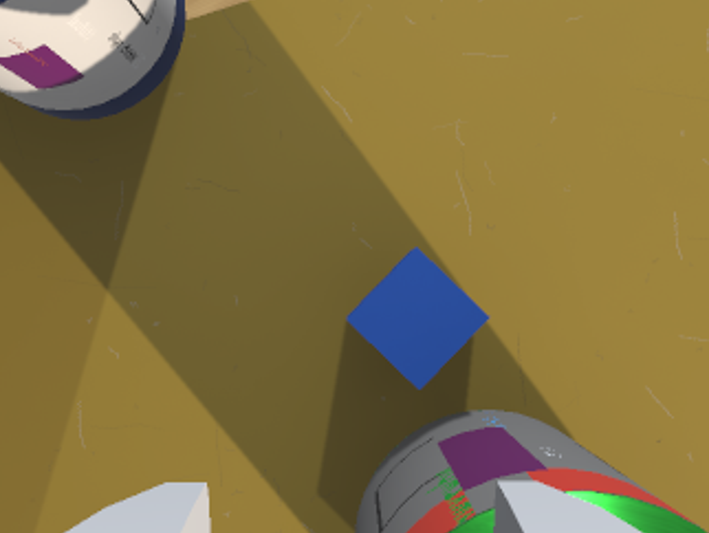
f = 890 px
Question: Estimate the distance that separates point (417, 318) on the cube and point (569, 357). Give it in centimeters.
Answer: 5.3 centimetres

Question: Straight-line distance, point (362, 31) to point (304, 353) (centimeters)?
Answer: 9.4 centimetres

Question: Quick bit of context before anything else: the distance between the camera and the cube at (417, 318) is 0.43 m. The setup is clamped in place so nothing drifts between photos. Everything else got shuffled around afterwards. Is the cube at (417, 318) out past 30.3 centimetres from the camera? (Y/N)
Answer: Y

